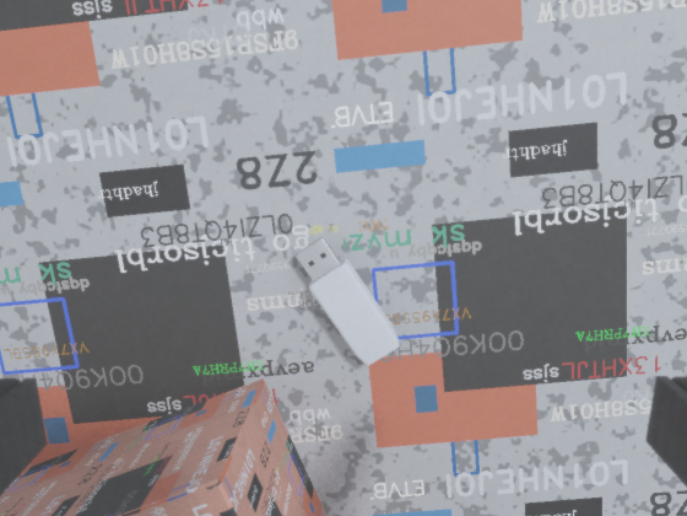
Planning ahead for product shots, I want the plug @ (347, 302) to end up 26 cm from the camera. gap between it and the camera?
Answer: 19.7 cm
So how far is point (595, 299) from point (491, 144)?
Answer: 7.2 cm
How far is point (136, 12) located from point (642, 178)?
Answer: 19.1 cm
